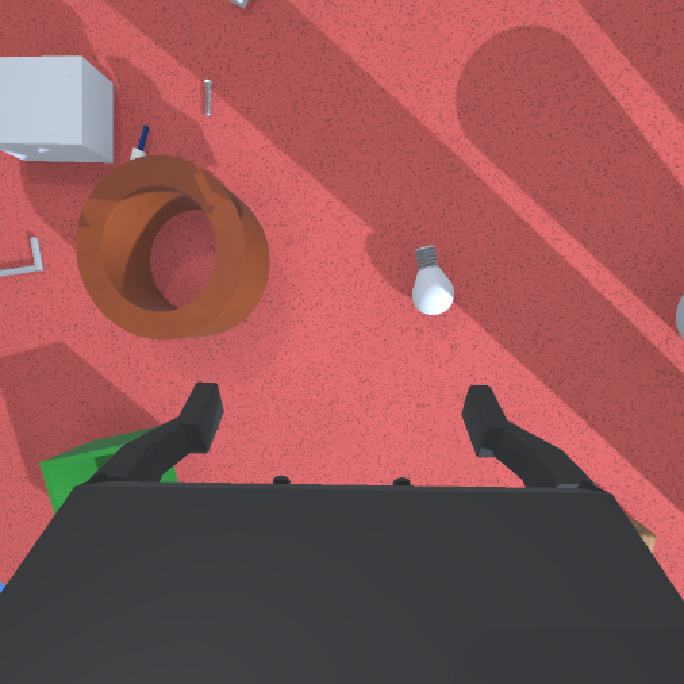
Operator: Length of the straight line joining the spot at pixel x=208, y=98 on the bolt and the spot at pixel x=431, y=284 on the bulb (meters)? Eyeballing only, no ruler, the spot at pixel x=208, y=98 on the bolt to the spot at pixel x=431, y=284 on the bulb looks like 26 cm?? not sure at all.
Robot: The direct distance between the spot at pixel x=208, y=98 on the bolt and the spot at pixel x=431, y=284 on the bulb works out to 0.205 m.
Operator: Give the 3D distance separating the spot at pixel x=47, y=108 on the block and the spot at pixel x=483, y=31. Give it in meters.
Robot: In the real scene, the spot at pixel x=47, y=108 on the block and the spot at pixel x=483, y=31 are separated by 0.291 m, point to point.
